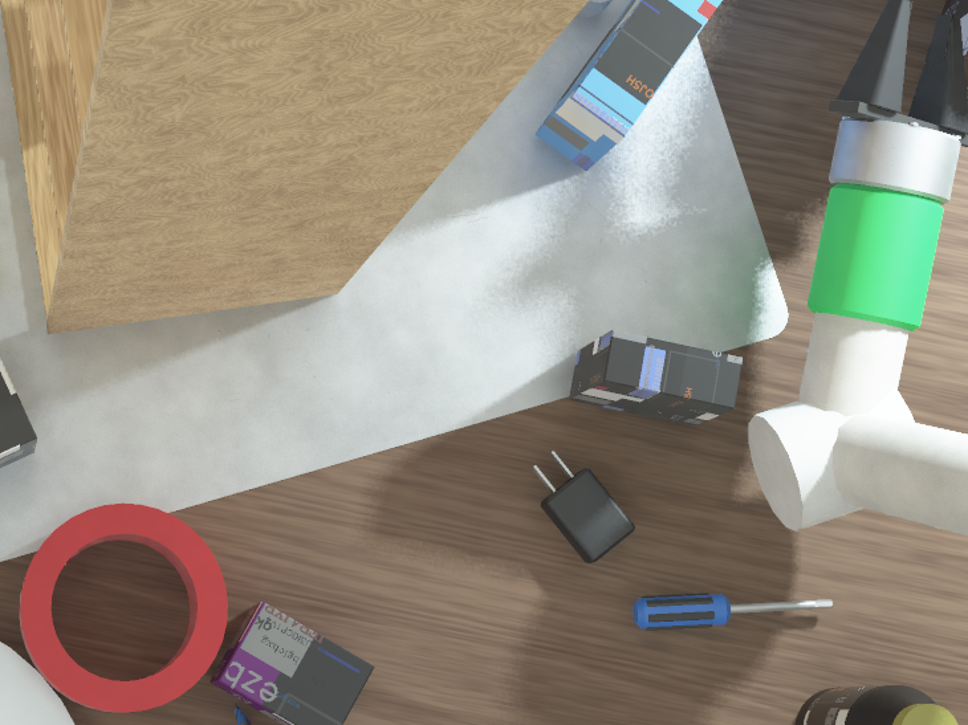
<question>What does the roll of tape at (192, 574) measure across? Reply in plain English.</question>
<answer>The true width of the roll of tape at (192, 574) is 0.11m.</answer>
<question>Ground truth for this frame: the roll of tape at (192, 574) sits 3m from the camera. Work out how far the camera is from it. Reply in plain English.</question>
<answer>The depth of the roll of tape at (192, 574) is 3m.</answer>
